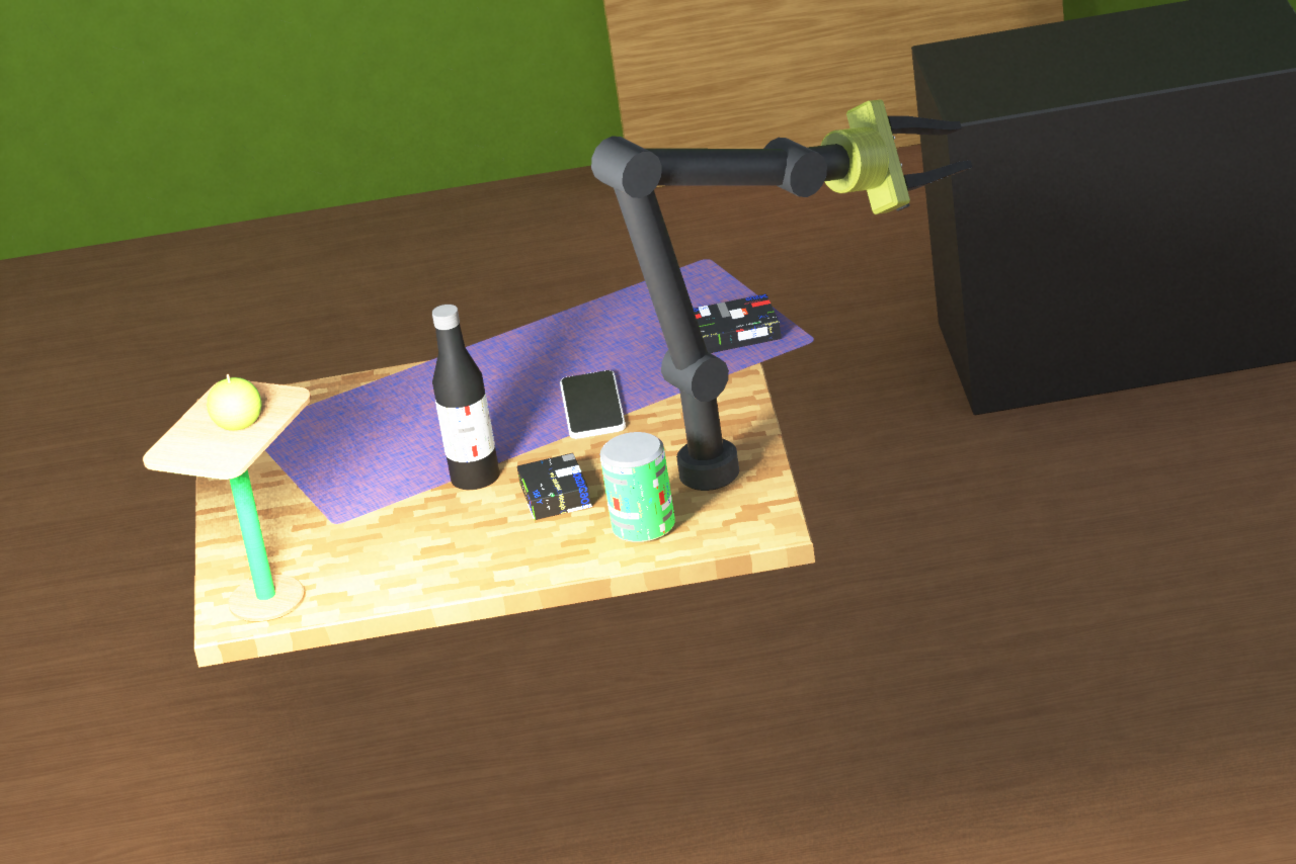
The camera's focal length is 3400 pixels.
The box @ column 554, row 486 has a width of 0.07 m.
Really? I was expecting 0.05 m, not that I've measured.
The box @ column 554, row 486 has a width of 0.07 m.
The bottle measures 0.06 m across.
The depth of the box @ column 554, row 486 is 4.01 m.
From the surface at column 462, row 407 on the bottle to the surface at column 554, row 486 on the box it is 0.14 m.
